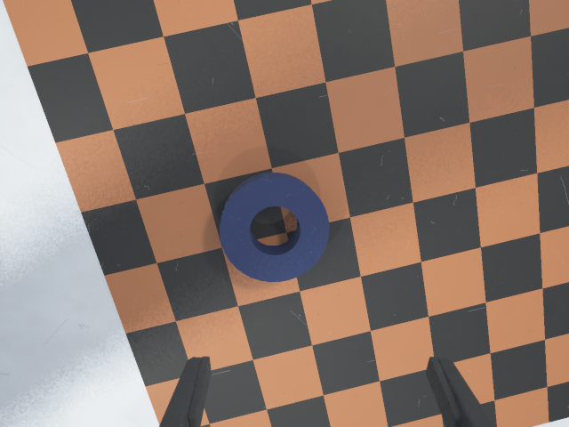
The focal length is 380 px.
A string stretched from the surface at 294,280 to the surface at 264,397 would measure 9.7 cm.
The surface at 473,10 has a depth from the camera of 23.3 cm.
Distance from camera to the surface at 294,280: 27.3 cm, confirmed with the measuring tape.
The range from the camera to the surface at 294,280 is 27.3 cm.
